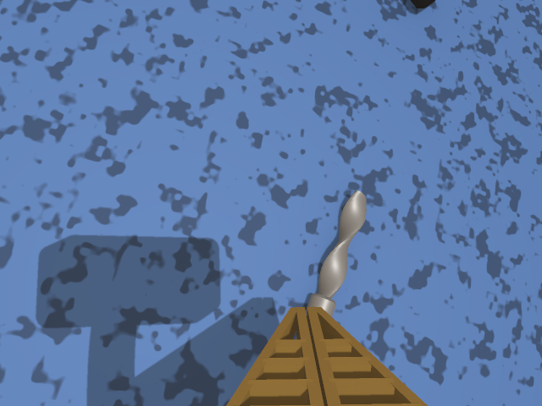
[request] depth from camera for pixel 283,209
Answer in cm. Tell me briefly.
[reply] Depth: 16 cm.
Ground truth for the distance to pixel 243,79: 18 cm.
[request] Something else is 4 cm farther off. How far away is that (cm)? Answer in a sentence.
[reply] That would be 22 cm.
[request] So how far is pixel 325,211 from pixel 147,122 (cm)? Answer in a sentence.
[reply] It comes to 9 cm.
